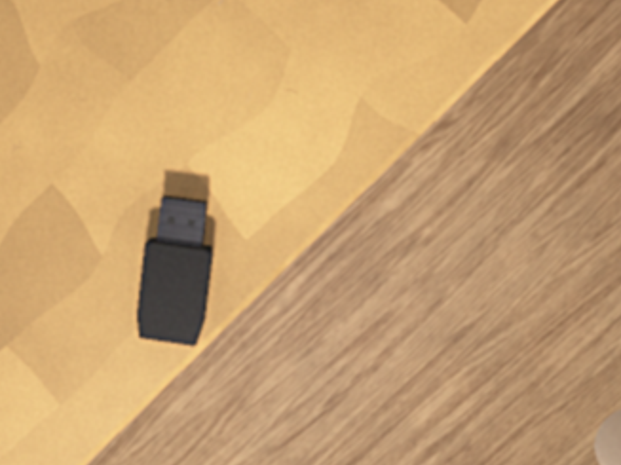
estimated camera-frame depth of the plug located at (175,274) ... 22.3 centimetres
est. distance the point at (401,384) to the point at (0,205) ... 79.3 centimetres
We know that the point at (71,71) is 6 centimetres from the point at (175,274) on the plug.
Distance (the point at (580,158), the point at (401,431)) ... 35.4 centimetres
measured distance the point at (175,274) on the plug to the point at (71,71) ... 6 centimetres
